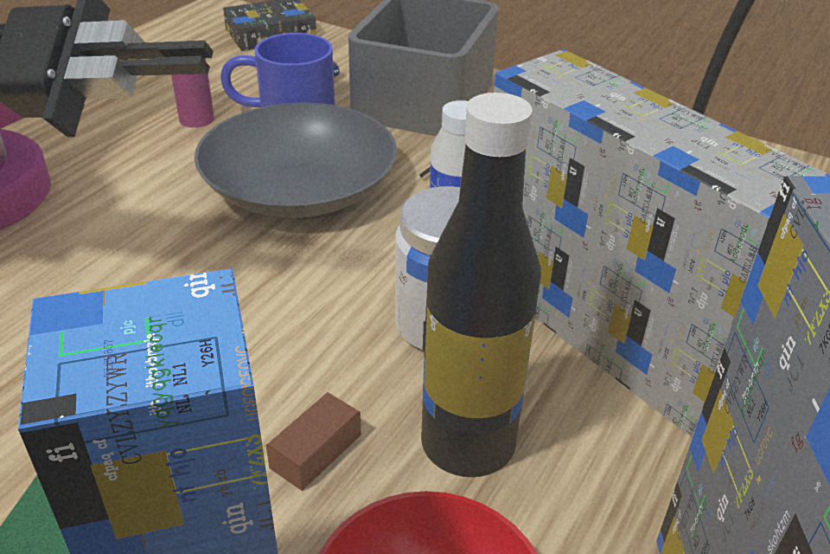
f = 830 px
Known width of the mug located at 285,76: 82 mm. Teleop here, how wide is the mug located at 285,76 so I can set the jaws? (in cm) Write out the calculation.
Physical size = 8.2 cm (as stated)
So the width is 8.2 cm.
